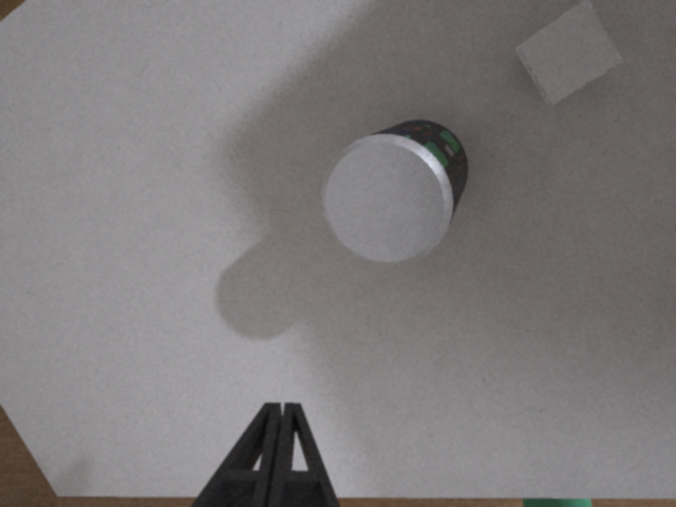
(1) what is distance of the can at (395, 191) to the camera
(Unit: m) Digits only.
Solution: 0.233
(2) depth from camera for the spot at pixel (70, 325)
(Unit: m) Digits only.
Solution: 0.545
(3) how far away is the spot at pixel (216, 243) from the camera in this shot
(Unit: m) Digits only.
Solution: 0.425
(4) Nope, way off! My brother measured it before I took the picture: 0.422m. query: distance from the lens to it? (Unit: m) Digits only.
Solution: 0.422
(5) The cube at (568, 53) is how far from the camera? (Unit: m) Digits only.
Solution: 0.244
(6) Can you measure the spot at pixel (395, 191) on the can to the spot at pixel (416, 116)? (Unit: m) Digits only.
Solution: 0.114
